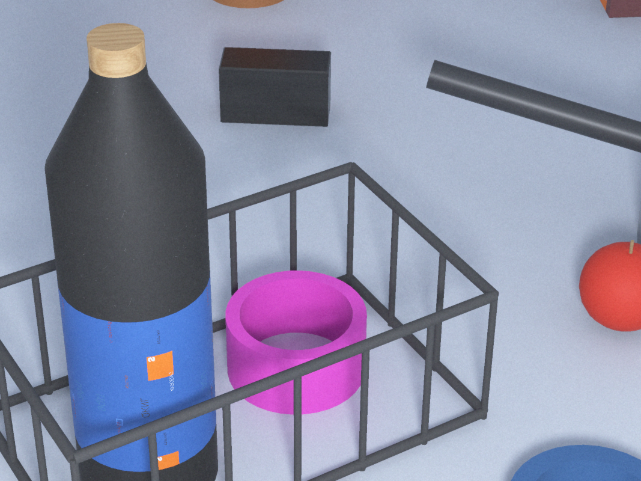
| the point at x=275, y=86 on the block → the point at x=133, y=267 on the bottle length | 48.4 cm. |
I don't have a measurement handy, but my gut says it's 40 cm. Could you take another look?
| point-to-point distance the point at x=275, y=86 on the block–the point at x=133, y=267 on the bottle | 48.4 cm. |
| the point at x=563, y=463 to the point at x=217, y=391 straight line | 24 cm. |
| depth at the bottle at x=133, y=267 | 86.4 cm. |
